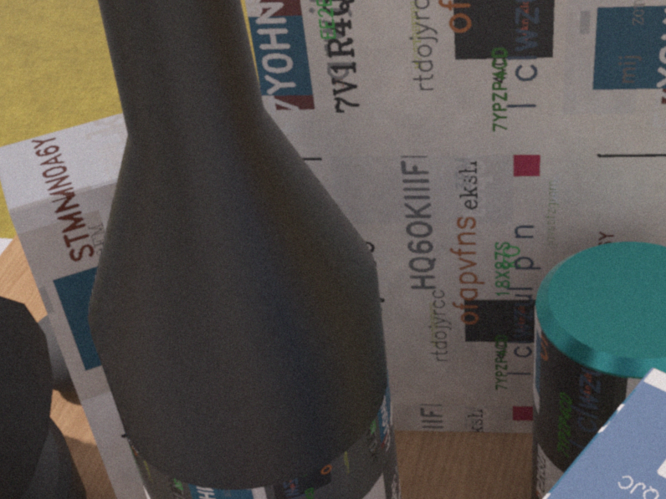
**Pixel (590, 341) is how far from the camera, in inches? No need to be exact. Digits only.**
14

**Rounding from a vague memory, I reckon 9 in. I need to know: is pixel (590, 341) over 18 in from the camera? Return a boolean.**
false

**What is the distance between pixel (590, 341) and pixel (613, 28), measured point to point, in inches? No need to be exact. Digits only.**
4

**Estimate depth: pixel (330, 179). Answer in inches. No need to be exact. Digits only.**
16

